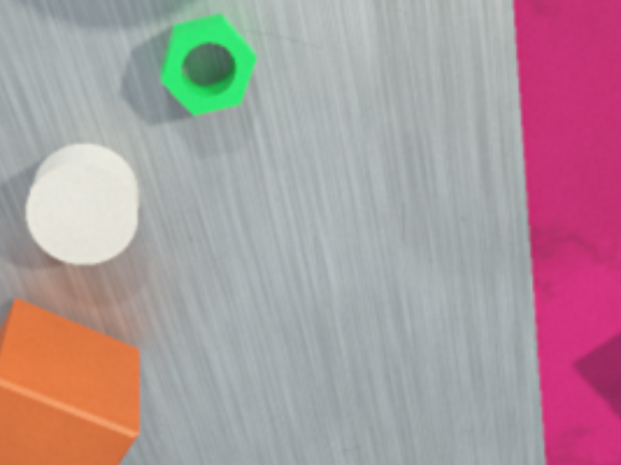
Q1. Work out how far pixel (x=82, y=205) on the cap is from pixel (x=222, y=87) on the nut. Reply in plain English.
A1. Straight line: 5.8 centimeters.

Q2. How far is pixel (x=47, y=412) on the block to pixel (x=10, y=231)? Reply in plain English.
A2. The distance is about 6.7 centimeters.

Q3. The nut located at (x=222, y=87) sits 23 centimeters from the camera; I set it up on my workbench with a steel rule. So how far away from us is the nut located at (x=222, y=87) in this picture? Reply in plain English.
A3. According to the information above, 23 centimeters.

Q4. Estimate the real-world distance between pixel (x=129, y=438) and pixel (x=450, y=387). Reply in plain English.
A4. Straight line: 12.5 centimeters.

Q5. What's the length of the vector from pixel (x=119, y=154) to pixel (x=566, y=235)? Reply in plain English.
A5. 14.9 centimeters

